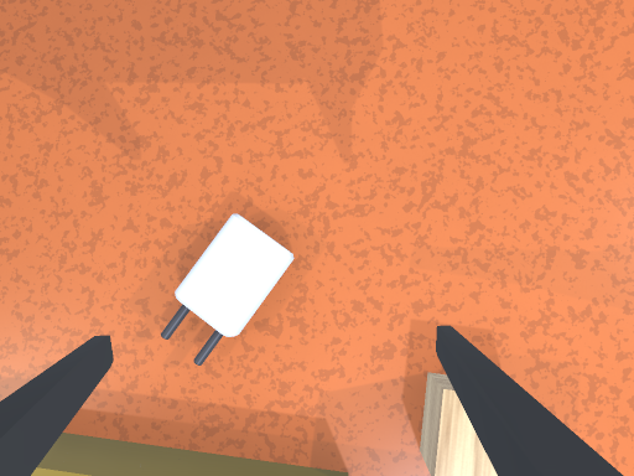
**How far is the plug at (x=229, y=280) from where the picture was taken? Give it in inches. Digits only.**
7.7

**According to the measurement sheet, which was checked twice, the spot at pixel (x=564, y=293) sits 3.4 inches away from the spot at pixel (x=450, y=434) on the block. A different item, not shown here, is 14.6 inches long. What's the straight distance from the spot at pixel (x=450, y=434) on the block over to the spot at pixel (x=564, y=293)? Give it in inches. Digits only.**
3.4

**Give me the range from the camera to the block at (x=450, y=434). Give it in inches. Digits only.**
6.7

